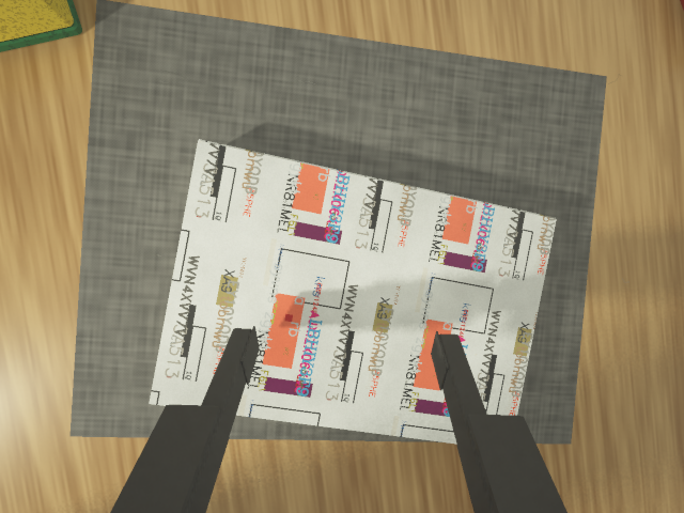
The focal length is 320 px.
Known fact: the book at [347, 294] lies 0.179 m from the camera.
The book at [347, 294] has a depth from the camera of 0.179 m.
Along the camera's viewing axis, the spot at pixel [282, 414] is 0.177 m out.
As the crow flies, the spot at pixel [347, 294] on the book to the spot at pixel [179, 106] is 0.147 m.
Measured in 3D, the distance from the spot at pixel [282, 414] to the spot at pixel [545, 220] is 0.186 m.
